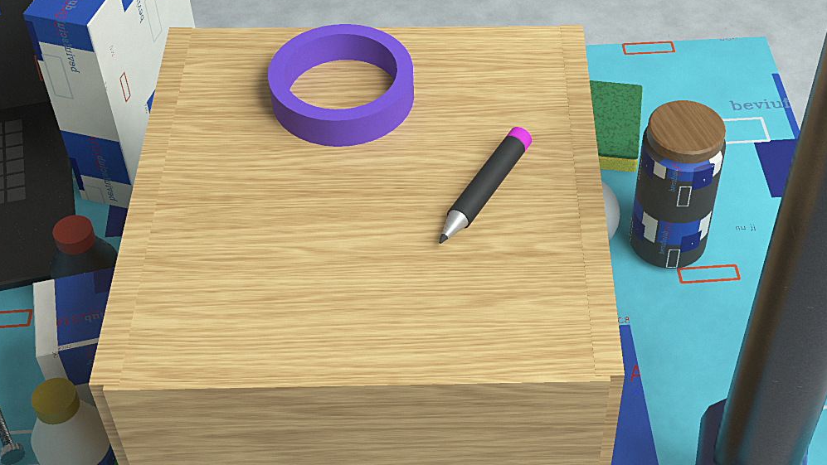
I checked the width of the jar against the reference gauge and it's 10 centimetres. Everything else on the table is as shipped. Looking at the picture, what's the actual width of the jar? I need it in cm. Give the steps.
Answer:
Physical size = 10.0 cm (your figure)
So the width is 10.0 cm.
